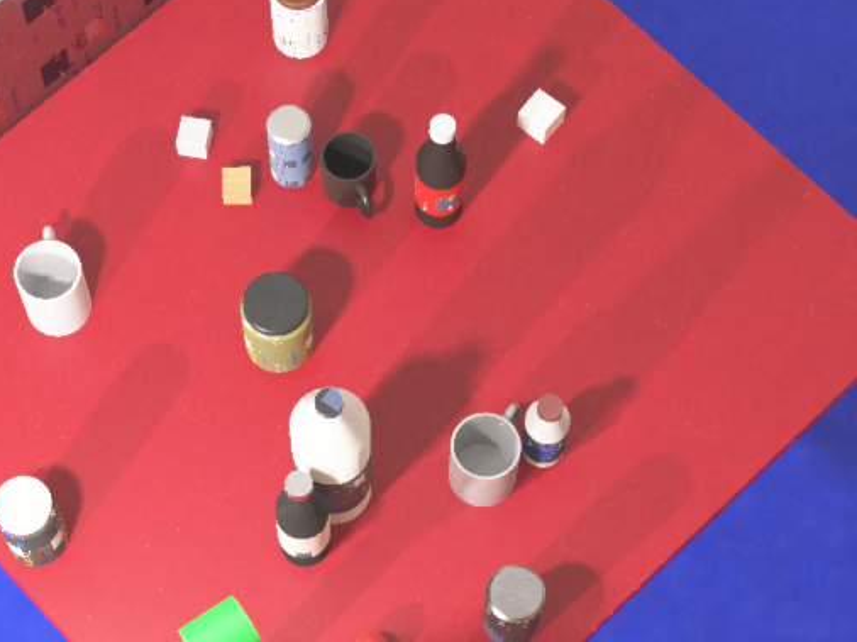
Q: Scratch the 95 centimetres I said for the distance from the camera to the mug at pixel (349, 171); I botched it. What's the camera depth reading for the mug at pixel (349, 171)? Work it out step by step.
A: Physical span: about 9.2 cm
Edges: (348, 132), (348, 207)
Span in the image = 207 - 132 = 75 px
Focal length: about 2400 px
Distance from the camera = focal length * physical span / span in the image = 2400 * 9.2 / 75 = 294.4 cm
